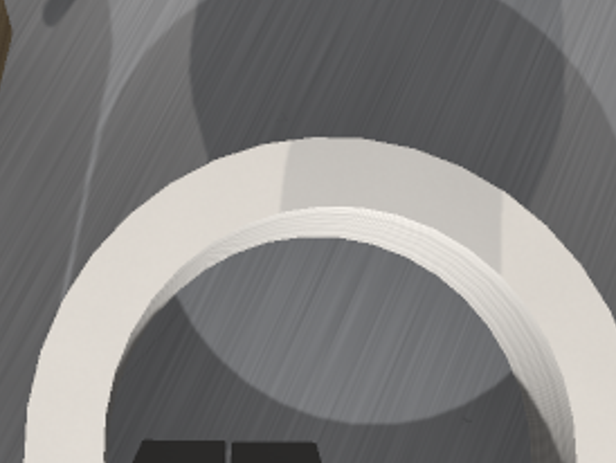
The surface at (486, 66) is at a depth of 0.241 metres.
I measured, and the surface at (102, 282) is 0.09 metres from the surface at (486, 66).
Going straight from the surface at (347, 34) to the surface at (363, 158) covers 0.04 metres.
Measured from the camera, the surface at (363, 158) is 0.205 metres away.
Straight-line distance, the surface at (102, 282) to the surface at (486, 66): 0.09 metres.
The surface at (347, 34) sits 0.235 metres from the camera.
